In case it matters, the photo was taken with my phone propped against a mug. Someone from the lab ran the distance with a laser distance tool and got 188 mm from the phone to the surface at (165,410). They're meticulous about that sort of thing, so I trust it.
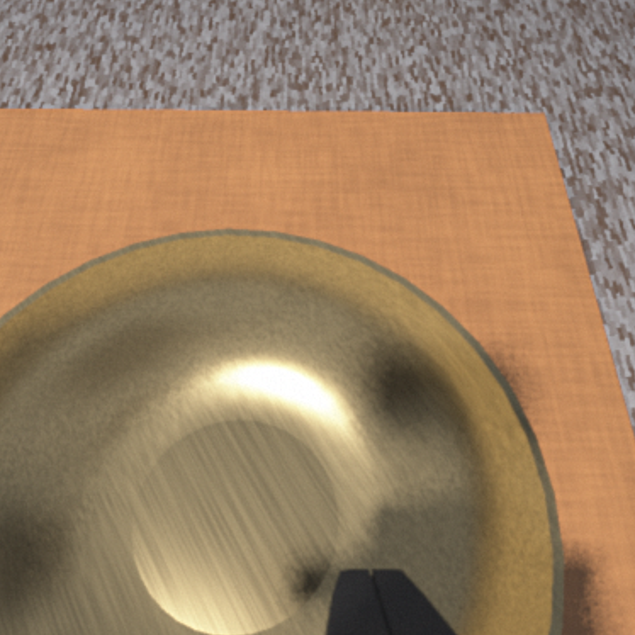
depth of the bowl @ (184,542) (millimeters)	165
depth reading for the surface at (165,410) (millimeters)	188
